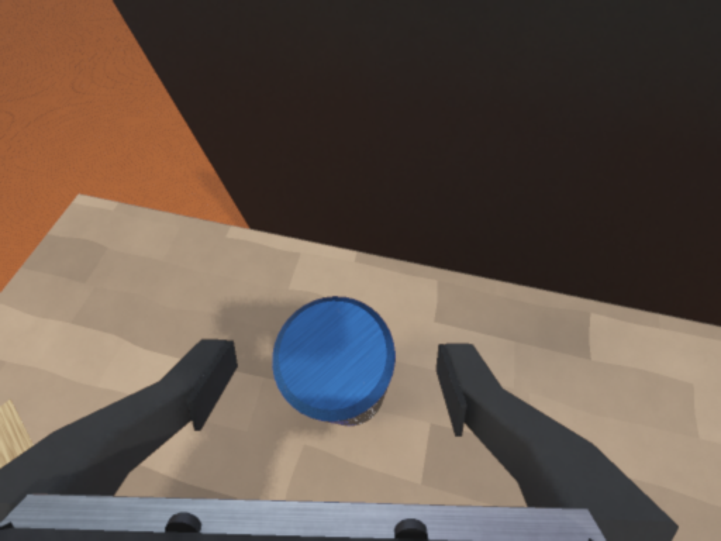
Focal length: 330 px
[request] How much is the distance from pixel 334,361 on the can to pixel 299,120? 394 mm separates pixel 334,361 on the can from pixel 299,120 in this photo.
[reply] From what you told me, 394 mm.
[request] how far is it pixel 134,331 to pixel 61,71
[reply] Straight line: 2013 mm.
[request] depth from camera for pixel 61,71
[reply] It's 1542 mm away.
